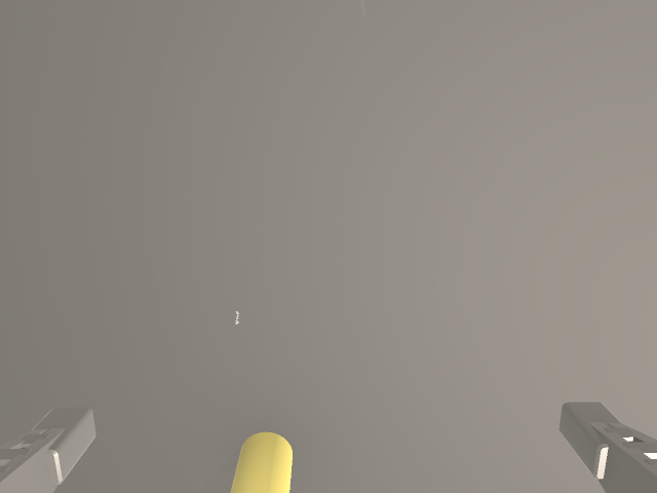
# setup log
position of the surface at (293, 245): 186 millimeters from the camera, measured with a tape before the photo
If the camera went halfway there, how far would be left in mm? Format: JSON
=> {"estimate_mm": 93}
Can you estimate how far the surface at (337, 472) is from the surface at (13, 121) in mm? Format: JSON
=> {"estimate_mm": 192}
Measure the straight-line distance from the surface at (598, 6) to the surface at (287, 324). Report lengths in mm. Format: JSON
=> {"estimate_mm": 162}
